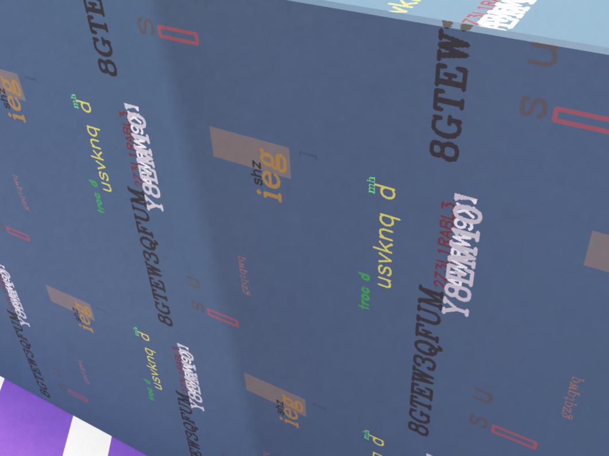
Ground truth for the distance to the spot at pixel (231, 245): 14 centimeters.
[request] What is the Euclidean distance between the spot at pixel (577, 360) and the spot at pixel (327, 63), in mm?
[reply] 61 millimeters
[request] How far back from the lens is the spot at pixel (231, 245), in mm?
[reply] 140 millimeters
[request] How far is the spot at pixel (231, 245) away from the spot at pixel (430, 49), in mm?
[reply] 62 millimeters
